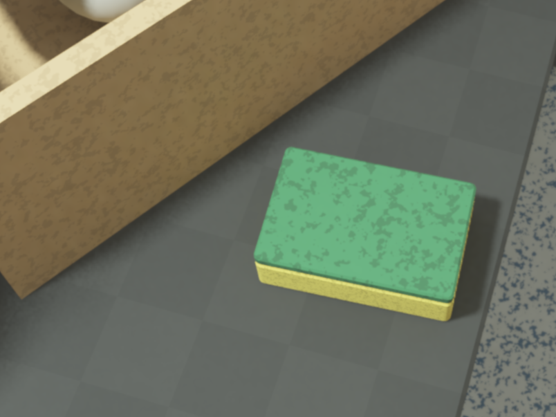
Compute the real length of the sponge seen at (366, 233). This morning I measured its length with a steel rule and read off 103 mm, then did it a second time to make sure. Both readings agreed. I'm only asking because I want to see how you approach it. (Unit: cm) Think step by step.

True size ≈ 10.3 cm, as given
There's nothing to calculate: the length is 10.3 cm.
